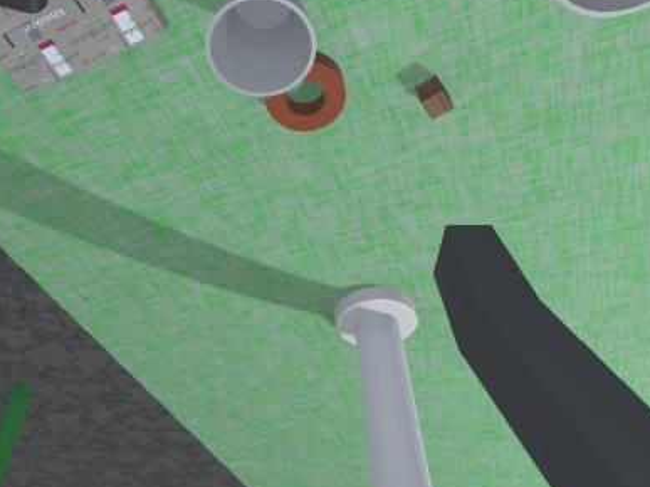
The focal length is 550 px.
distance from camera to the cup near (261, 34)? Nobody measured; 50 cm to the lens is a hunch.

approximately 39 cm

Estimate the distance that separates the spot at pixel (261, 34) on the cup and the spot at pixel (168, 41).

approximately 7.3 cm

